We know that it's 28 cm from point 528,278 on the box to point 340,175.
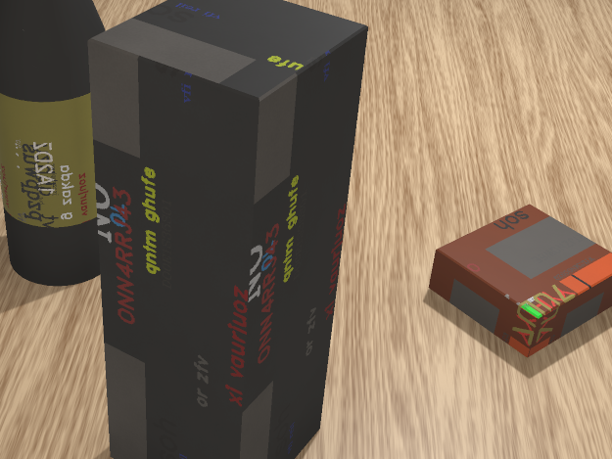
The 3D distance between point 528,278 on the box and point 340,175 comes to 28 cm.
